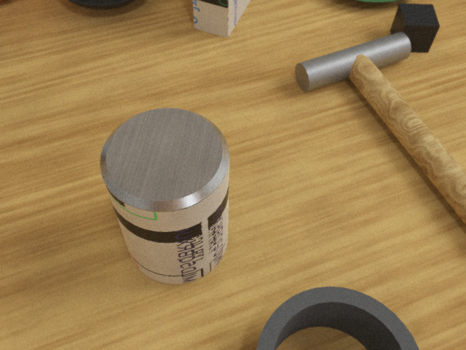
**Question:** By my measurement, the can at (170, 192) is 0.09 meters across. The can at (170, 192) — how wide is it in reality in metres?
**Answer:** 0.09

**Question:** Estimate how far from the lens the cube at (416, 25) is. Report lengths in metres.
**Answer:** 0.605

